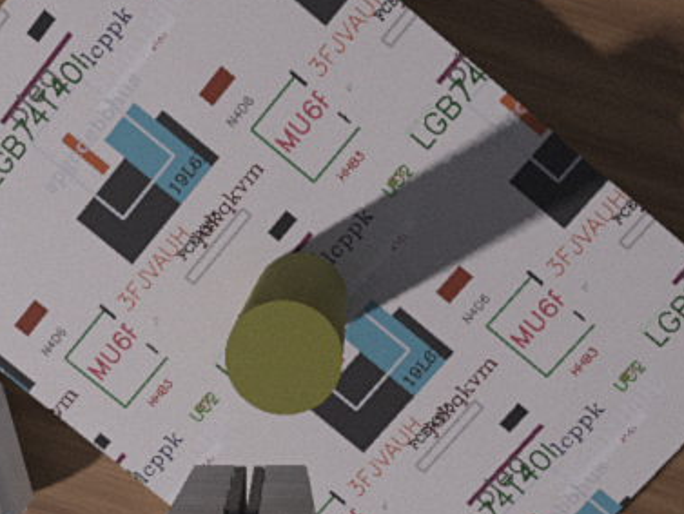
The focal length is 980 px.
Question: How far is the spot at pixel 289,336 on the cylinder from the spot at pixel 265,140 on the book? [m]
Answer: 0.068 m

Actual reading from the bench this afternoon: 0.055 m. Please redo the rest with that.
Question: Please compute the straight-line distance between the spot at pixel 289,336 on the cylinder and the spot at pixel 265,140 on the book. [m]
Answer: 0.055 m

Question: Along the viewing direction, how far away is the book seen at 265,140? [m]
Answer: 0.204 m

